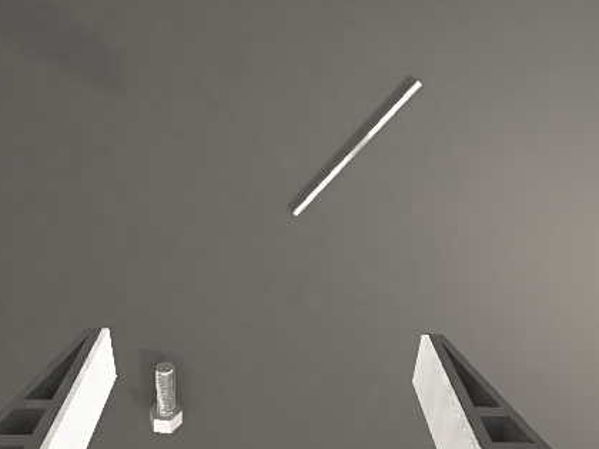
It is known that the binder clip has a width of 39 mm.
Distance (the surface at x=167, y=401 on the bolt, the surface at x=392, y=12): 217 mm
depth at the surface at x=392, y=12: 187 mm
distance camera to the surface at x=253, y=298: 237 mm
